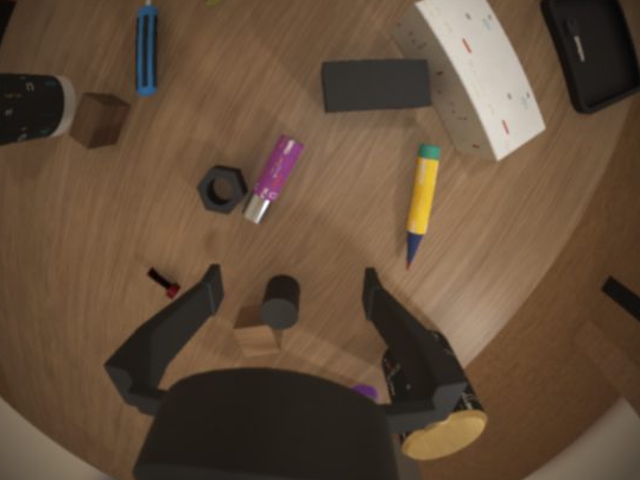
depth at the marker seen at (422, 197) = 209 mm
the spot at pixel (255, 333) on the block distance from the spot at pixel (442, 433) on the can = 170 mm
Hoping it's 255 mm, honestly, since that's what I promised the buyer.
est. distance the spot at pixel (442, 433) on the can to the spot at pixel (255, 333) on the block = 170 mm
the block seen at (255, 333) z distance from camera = 232 mm
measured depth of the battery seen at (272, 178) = 199 mm
